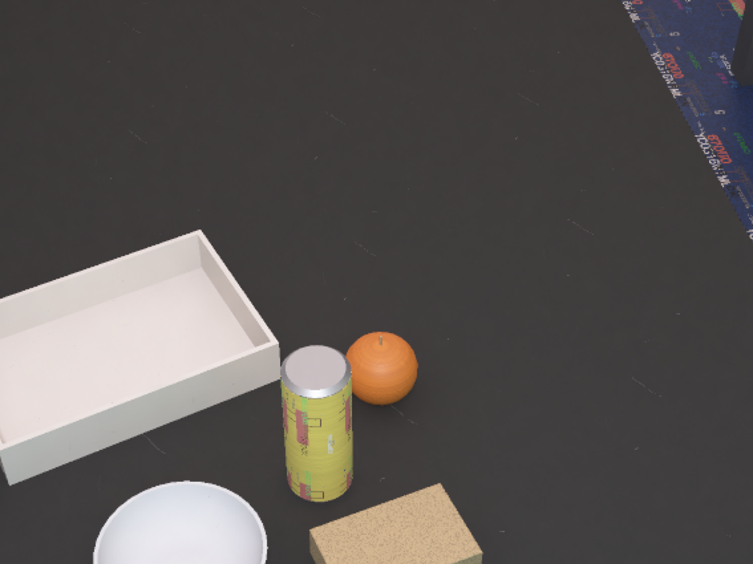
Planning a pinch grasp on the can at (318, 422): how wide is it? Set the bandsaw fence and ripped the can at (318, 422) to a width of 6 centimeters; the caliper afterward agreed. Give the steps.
Physical size ≈ 6.0 cm (given)
Answer: 6.0 cm
